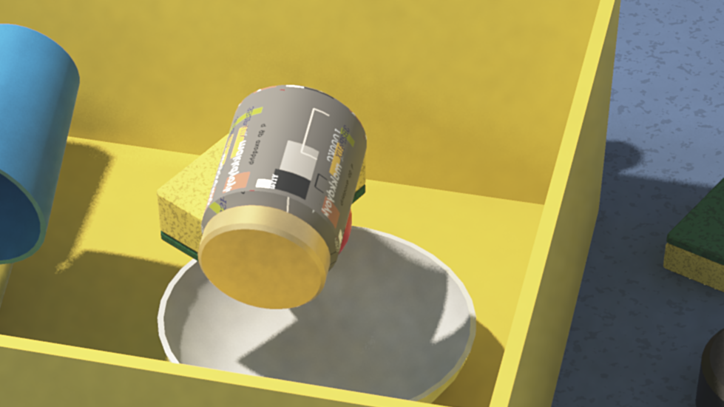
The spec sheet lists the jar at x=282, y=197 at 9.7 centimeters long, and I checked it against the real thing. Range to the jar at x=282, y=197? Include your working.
Actual span = 9.7 cm (your figure)
Edges: (252, 305), (309, 87)
Span in the image = sqrt((309 - 252)^2 + (305 - 87)^2) = 225 px
Focal length: about 2370 px
Depth = focal length * actual span / span in the image = 2370 * 9.7 / 225 = 102.2 cm
